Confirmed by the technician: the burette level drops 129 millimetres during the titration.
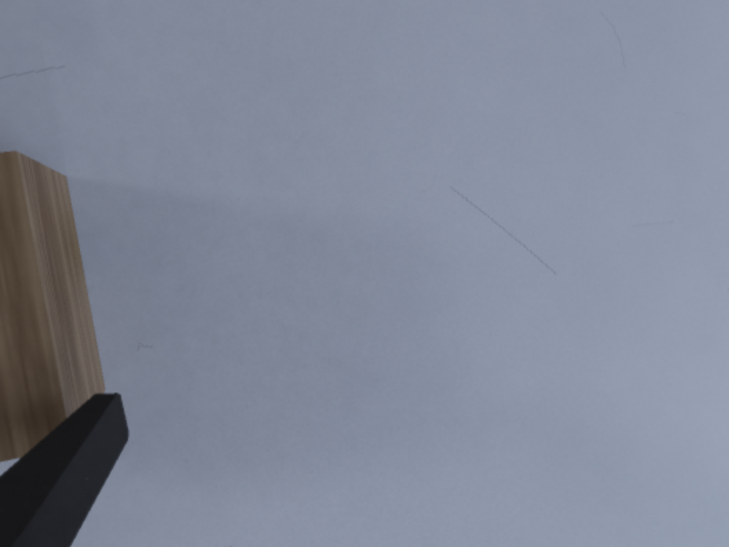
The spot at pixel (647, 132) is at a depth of 215 millimetres.
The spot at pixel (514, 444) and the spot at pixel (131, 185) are 124 millimetres apart.
